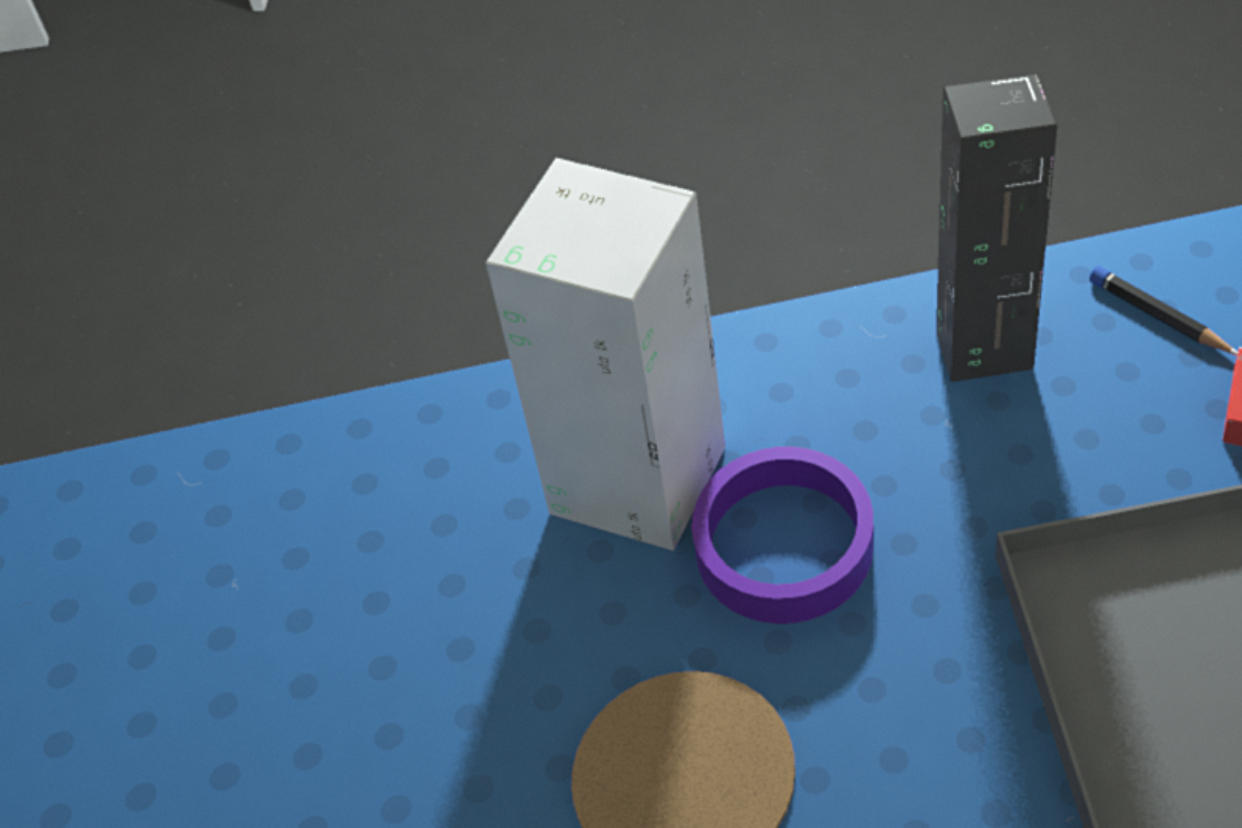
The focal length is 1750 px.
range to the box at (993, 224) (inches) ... 34.9
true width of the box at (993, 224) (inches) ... 2.2
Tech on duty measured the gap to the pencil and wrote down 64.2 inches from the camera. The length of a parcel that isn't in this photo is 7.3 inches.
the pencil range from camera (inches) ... 64.2
